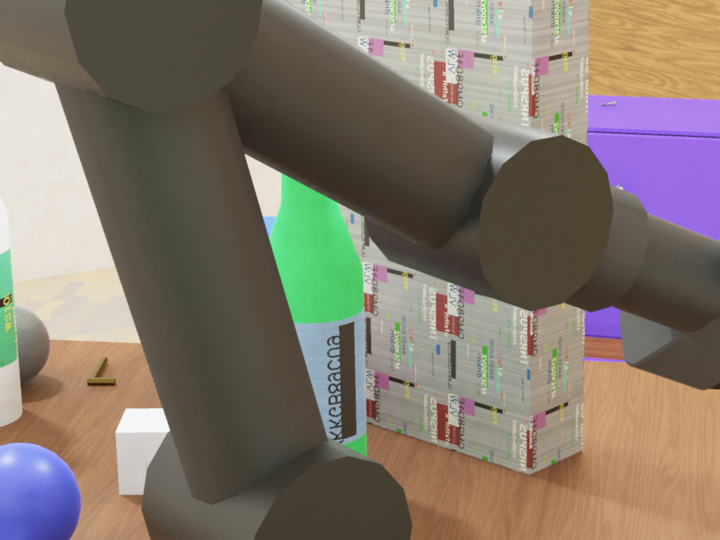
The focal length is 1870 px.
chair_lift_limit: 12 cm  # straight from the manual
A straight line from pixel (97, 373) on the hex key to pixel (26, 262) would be 352 cm long.
